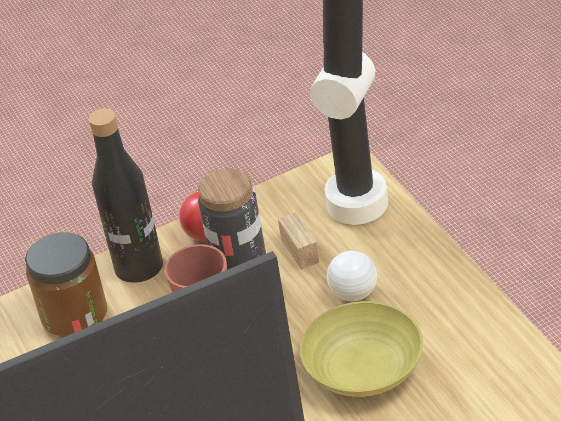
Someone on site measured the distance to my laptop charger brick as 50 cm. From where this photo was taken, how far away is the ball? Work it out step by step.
Real span ~ 5.6 cm
Edges: (330, 287), (374, 264)
Span in pixels = sqrt((374 - 330)**2 + (287 - 264)**2) = 50 px
Focal length ~ 1640 px
Distance from the camera = focal length * real span / span in pixels = 1640 * 5.6 / 50 = 183.7 cm
